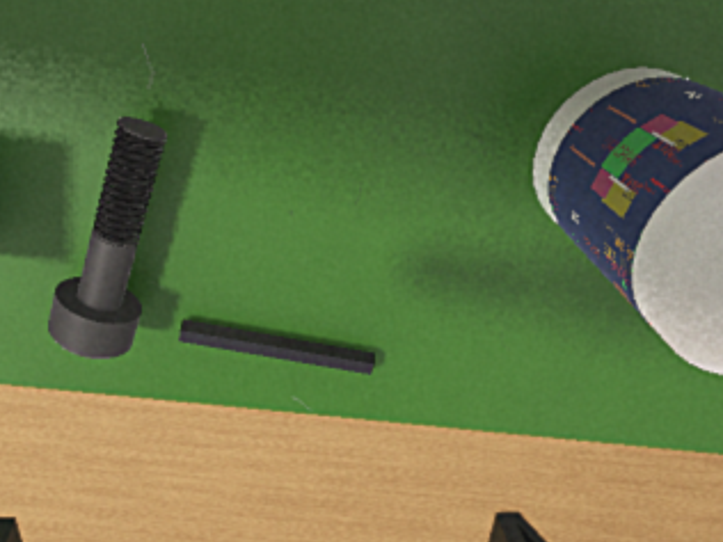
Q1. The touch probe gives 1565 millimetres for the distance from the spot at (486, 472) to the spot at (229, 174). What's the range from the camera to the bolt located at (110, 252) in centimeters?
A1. 24.6cm.

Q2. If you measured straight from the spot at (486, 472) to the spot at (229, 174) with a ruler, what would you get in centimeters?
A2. 156.5cm.

